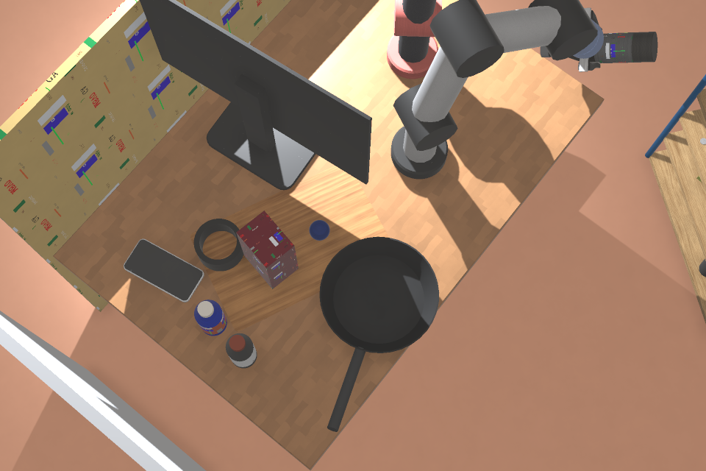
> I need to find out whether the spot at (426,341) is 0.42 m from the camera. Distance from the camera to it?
That's 2.76 m.
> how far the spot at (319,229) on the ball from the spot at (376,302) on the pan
About 0.19 m, straight-line.
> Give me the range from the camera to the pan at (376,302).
Close to 2.03 m.
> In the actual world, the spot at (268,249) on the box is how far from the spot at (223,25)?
About 0.65 m.
